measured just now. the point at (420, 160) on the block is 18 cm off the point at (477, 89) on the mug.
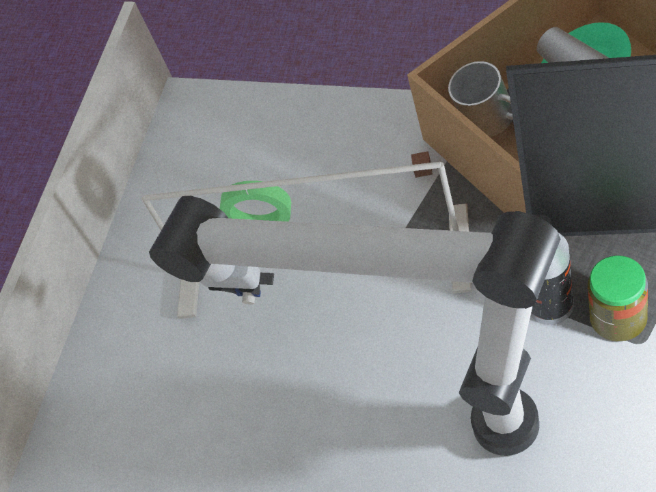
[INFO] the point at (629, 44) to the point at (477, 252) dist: 90 cm.
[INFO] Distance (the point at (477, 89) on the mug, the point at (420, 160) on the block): 18 cm.
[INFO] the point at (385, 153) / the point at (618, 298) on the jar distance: 65 cm.
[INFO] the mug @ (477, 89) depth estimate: 236 cm.
